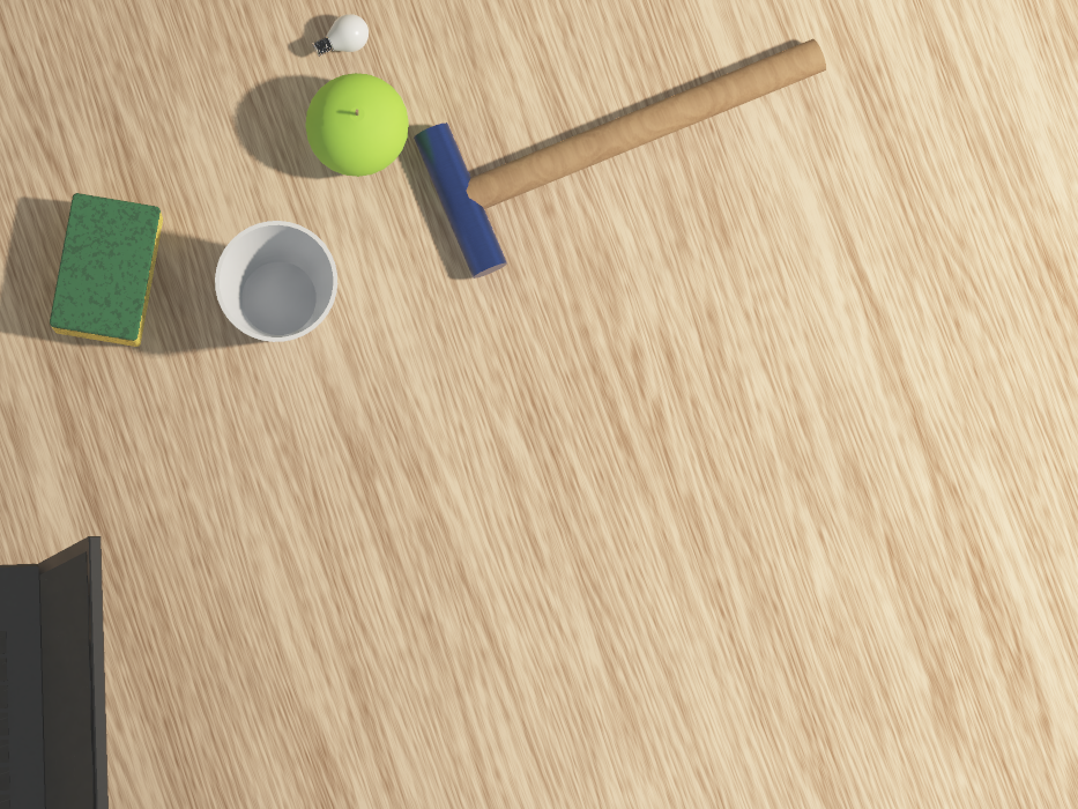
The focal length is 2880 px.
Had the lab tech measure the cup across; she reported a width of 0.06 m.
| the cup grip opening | 0.06 m |
